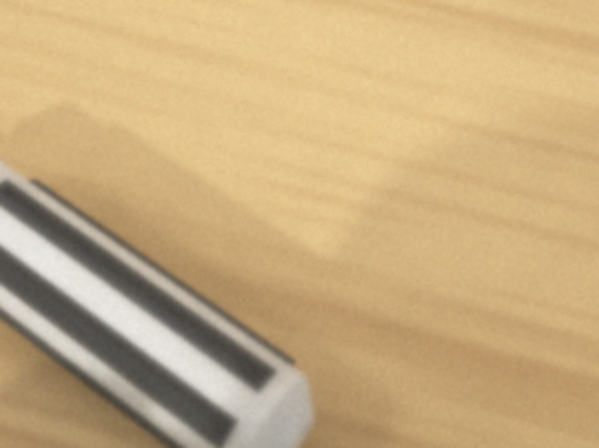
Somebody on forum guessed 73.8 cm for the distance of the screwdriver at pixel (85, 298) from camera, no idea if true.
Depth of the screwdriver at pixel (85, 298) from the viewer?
9.8 cm.
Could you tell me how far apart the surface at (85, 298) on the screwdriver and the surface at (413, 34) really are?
Estimated: 6.2 cm.
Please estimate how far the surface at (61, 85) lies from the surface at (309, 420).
Roughly 5.8 cm.
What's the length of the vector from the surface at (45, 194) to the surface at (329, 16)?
About 5 cm.
